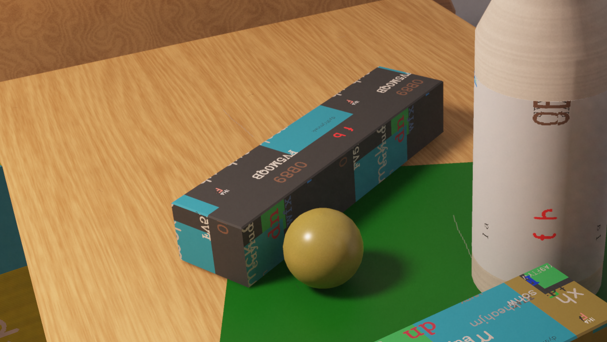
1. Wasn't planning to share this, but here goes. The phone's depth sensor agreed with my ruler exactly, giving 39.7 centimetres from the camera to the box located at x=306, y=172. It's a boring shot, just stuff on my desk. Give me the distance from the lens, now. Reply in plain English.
Along the camera's viewing axis, the box located at x=306, y=172 is 39.7 centimetres out.
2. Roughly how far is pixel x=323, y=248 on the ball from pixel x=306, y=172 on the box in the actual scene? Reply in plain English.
From pixel x=323, y=248 on the ball to pixel x=306, y=172 on the box it is 4.8 centimetres.
